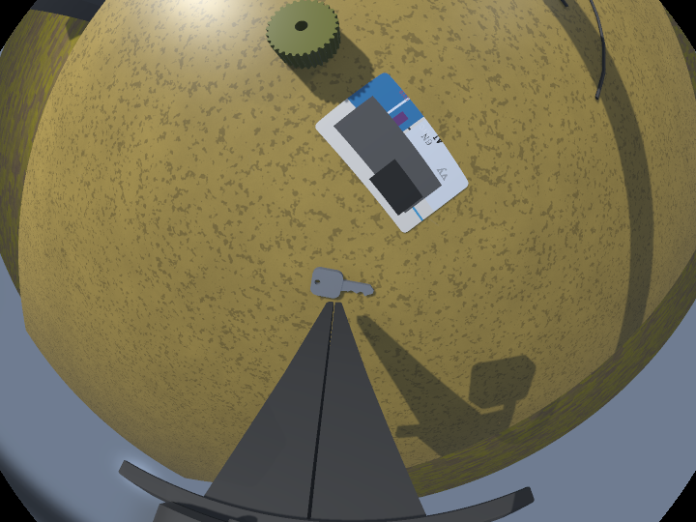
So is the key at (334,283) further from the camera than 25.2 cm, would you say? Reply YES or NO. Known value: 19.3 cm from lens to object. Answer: NO
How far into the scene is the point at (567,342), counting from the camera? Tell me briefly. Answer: That's 23.3 cm.
